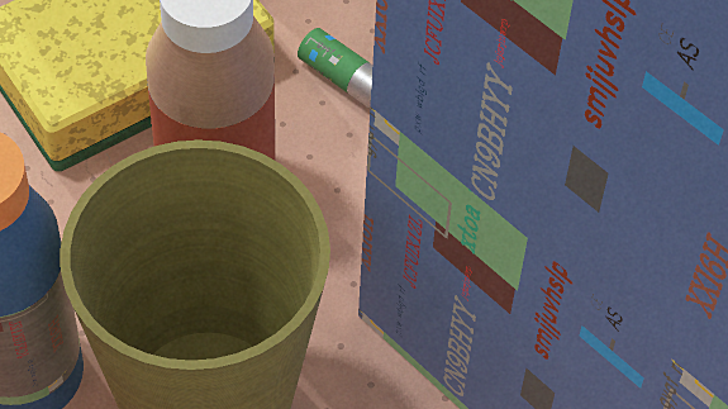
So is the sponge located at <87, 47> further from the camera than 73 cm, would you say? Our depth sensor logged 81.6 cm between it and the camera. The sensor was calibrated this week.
yes
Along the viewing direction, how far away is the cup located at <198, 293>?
approx. 75.1 cm
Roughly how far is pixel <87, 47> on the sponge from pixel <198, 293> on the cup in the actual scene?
approx. 13.6 cm
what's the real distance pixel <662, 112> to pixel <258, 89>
approx. 24 cm
